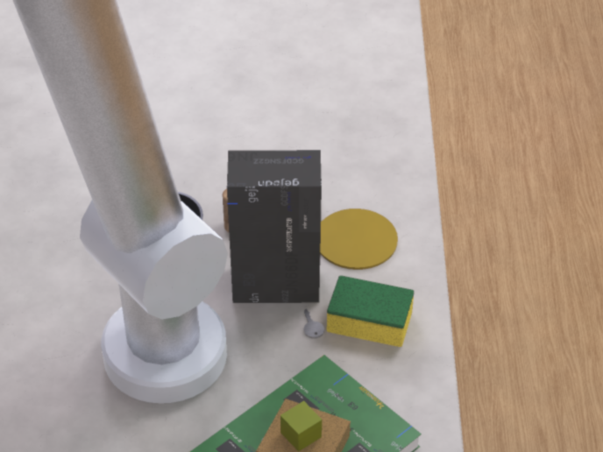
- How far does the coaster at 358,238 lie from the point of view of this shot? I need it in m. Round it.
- 1.6 m
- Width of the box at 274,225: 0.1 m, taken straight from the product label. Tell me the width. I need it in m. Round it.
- 0.1 m
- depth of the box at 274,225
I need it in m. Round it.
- 1.5 m
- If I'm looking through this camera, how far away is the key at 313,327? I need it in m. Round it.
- 1.6 m
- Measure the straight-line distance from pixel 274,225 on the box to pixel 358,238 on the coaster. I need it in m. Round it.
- 0.2 m
